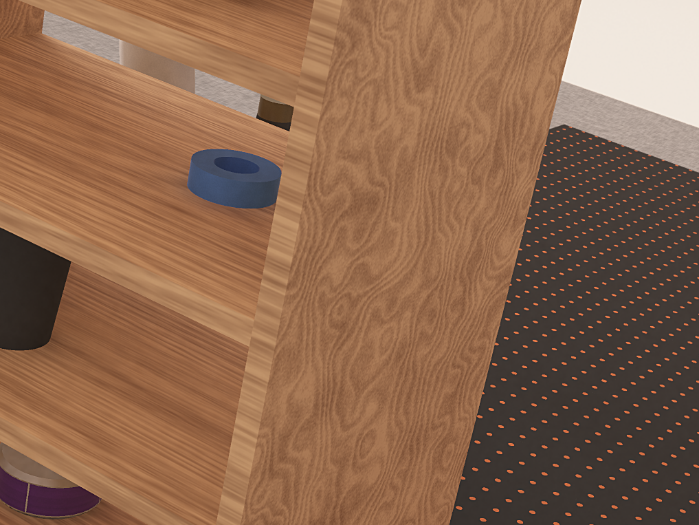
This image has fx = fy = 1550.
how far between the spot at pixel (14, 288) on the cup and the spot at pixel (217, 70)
0.3m
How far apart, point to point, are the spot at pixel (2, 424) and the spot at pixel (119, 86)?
0.336m
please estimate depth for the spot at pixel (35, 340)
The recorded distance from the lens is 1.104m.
1.104m
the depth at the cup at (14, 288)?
1.075m
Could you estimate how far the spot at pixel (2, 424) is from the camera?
1.011m
